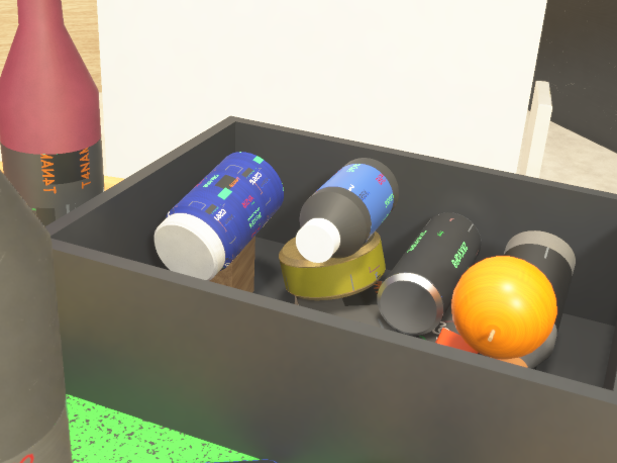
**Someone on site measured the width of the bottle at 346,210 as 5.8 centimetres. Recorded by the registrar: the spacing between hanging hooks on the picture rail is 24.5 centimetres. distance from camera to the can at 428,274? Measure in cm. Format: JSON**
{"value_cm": 73.1}

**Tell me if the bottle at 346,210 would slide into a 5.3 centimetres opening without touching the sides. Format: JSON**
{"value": false}

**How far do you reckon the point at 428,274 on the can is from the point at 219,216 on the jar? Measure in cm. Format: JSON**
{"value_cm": 18.4}

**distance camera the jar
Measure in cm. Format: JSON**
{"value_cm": 73.2}

